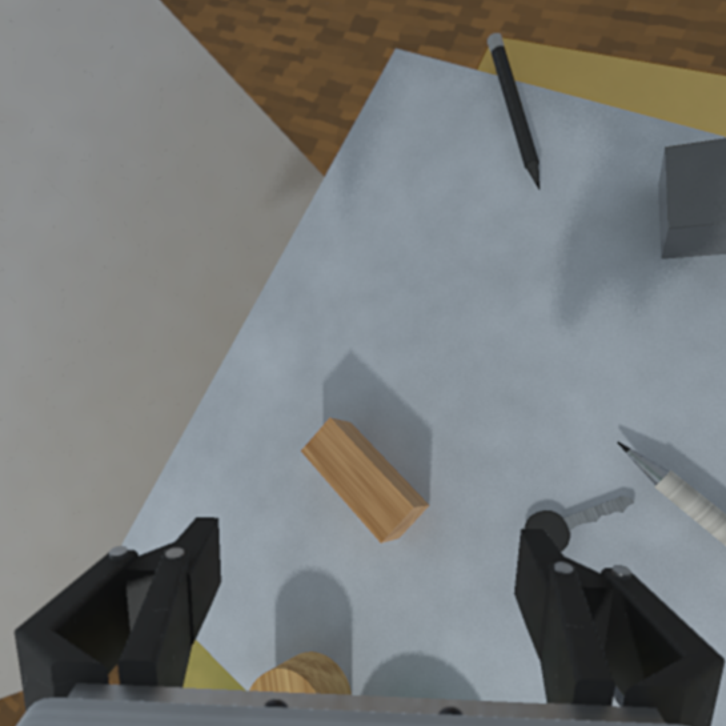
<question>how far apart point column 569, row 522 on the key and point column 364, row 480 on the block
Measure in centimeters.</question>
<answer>8.8</answer>
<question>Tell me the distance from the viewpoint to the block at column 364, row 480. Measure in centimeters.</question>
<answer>25.4</answer>
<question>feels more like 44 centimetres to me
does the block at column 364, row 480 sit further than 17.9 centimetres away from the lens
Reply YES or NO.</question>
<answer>YES</answer>
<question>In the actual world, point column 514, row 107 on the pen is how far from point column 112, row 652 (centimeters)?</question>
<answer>27.4</answer>
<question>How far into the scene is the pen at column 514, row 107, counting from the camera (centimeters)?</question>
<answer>27.7</answer>
